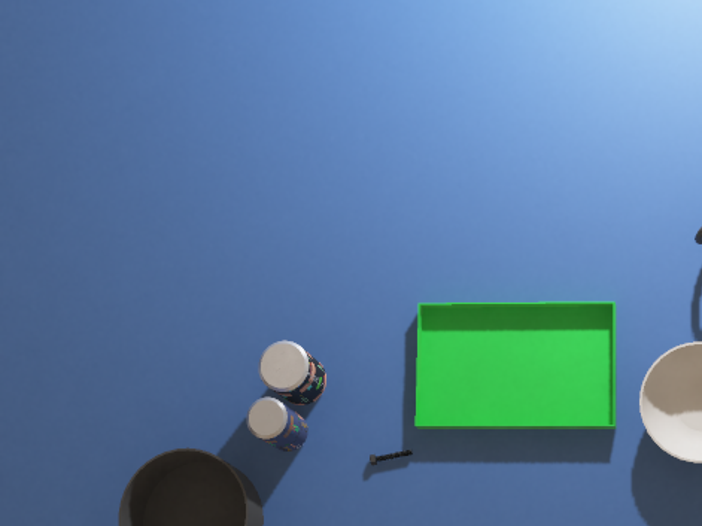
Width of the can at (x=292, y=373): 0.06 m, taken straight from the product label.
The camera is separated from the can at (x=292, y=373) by 2.43 m.
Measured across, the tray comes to 0.16 m.
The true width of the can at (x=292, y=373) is 0.06 m.
